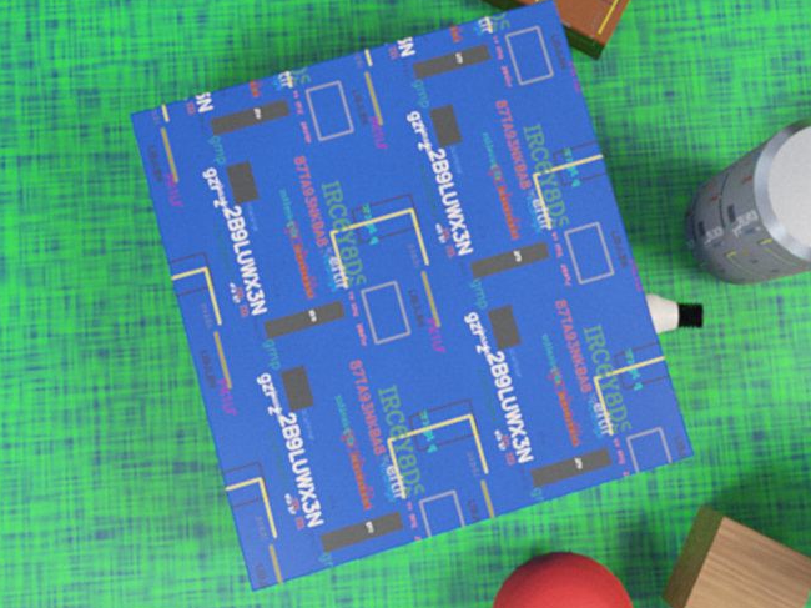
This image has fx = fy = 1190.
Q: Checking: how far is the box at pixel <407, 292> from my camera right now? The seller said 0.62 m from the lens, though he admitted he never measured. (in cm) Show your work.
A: Actual span ≈ 17.0 cm
Endpoints: (191, 352), (622, 220)
Span in the image = √((622 - 191)² + (352 - 220)²) = 451 px
Distance = focal length × actual span / span in the image = 1190 × 17.0 / 451 = 44.9 cm
